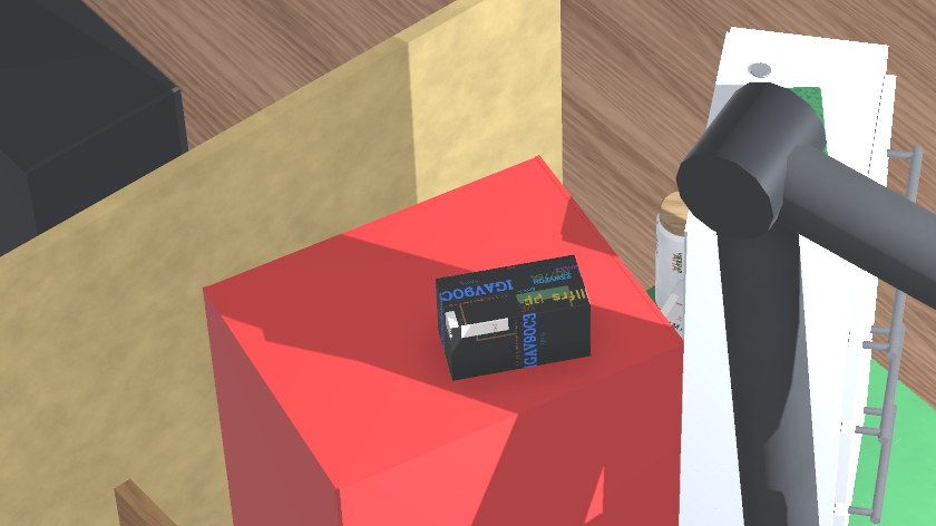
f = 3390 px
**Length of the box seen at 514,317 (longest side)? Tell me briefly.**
About 0.14 m, I think.

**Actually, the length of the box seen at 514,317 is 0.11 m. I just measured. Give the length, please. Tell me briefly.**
0.11 m.

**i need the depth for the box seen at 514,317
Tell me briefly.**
The depth is 2.42 m.

